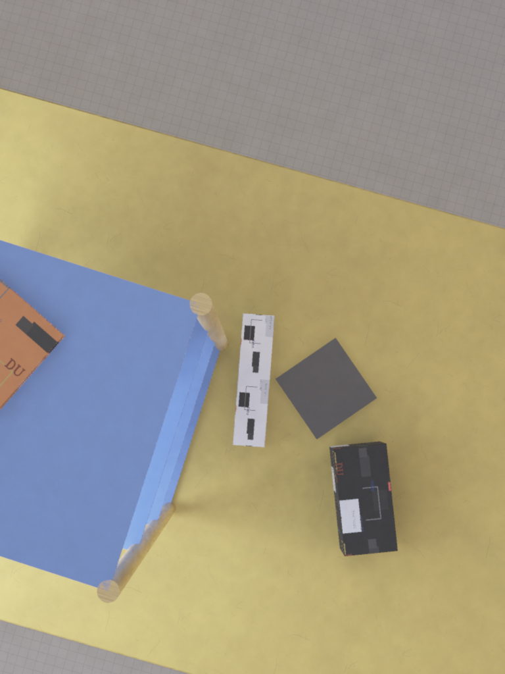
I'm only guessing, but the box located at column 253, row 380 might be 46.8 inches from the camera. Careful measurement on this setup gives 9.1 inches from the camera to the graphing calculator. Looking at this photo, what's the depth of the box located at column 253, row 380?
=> 62.8 inches.
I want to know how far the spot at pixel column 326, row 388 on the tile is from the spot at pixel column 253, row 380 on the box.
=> 4.3 inches.
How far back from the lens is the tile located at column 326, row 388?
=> 64.1 inches.
